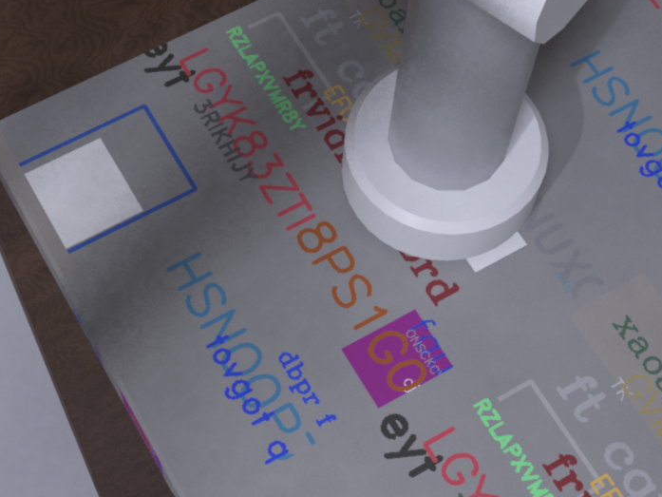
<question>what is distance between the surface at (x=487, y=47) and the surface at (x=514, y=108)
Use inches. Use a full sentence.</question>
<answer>In the real scene, the surface at (x=487, y=47) and the surface at (x=514, y=108) are separated by 2.5 in, point to point.</answer>
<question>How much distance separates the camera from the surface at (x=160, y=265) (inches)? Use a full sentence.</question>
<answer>Seen from the camera, the surface at (x=160, y=265) lies at a depth of 25 in.</answer>
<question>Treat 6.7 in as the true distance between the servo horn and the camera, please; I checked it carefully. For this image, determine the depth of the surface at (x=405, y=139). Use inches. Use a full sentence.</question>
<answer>The distance from the camera to the surface at (x=405, y=139) is 23.6 in.</answer>
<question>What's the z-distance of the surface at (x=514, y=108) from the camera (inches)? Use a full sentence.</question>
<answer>The distance from the camera to the surface at (x=514, y=108) is 22.6 in.</answer>
